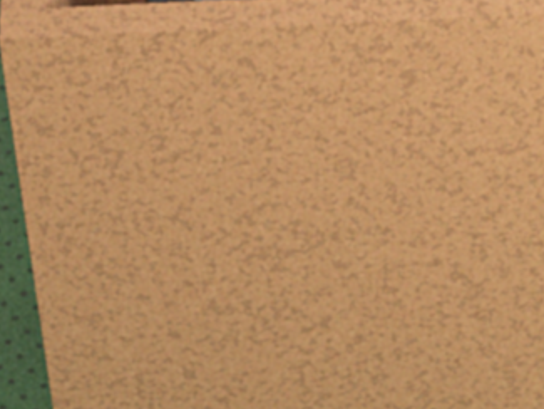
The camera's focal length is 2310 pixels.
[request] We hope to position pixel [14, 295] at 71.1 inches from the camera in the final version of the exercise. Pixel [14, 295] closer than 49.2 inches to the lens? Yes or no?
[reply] Yes.
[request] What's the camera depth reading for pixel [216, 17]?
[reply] Roughly 23.2 inches.
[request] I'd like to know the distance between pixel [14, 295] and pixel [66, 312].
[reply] Roughly 6.4 inches.
